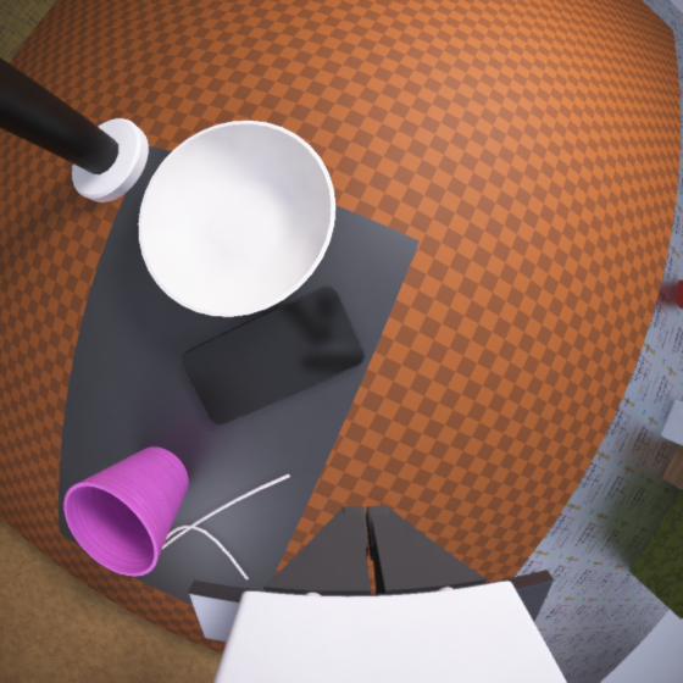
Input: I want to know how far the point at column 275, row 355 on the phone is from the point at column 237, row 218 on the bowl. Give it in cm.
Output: ~13 cm
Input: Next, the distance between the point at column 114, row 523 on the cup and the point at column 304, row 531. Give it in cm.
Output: ~19 cm
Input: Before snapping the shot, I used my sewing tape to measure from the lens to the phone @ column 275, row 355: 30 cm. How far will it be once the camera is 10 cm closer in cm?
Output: 20 cm
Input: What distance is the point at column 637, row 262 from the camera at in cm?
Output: ~32 cm
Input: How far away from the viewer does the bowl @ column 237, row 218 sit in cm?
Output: ~29 cm
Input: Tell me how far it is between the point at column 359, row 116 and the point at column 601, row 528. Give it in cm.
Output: ~228 cm
